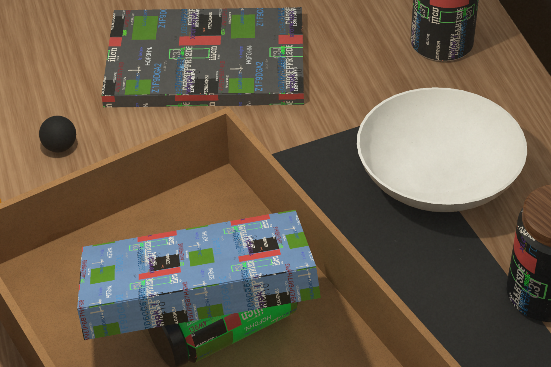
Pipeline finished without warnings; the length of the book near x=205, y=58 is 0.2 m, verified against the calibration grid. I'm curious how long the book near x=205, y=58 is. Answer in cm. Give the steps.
Actual span = 20.0 cm (your figure)
There's nothing to calculate: the length is 20.0 cm.
